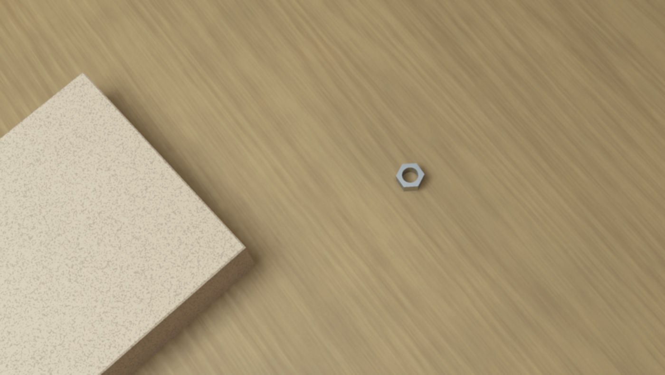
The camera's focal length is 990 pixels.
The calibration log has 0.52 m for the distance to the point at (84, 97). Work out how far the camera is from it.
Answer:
0.52 m
